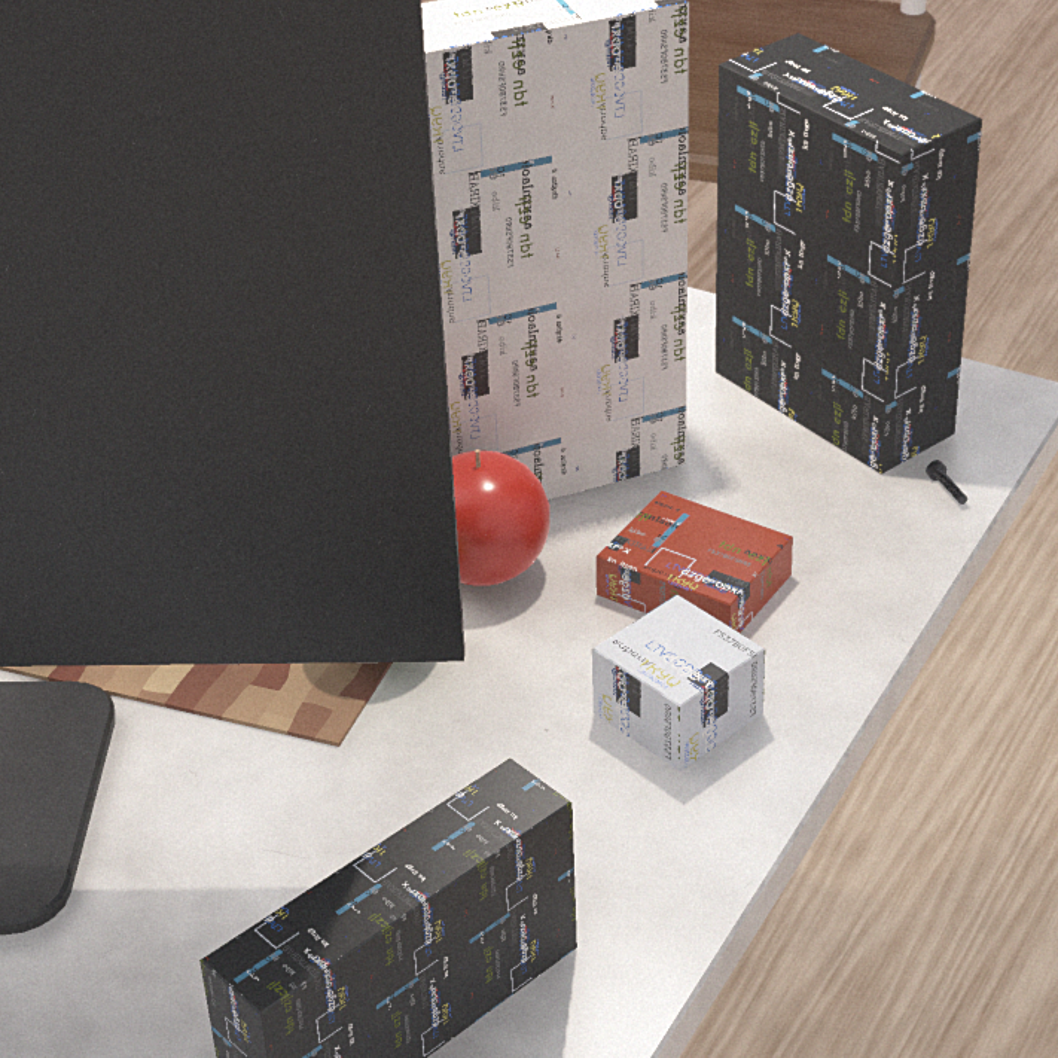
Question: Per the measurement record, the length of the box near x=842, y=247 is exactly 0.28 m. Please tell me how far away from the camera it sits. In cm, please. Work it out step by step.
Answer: True size = 28.0 cm, as given
Edges: (820, 437), (853, 59)
Size in the image = √((853 - 820)² + (437 - 59)²) = 379 px
Focal length ≈ 2330 px
Distance from the camera = focal length × true size / size in the image = 2330 × 28.0 / 379 = 172.1 cm
